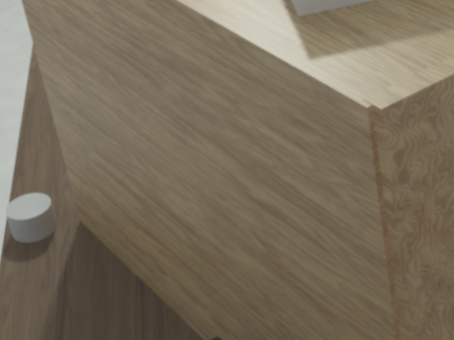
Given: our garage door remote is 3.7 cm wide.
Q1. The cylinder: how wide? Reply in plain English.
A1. Roughly 4.2 cm.

